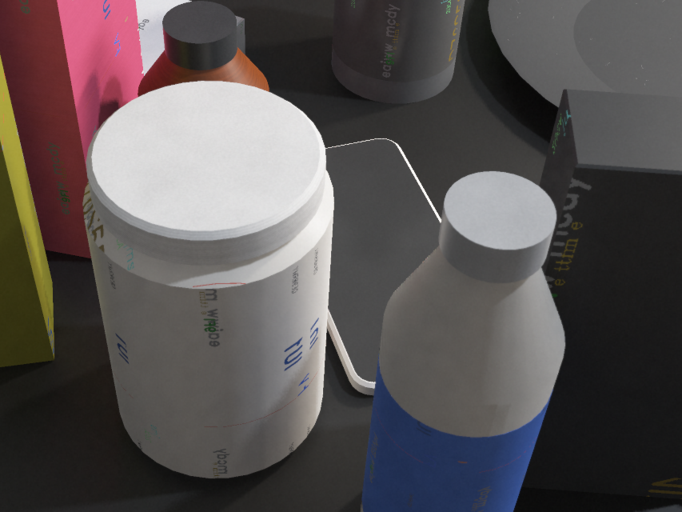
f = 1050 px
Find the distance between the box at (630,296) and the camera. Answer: 32.9 centimeters
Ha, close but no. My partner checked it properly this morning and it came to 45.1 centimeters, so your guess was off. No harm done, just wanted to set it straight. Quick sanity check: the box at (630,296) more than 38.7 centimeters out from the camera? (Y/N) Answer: Y
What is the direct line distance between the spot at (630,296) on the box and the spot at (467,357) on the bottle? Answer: 9.3 centimeters
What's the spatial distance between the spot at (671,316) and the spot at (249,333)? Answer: 18.6 centimeters
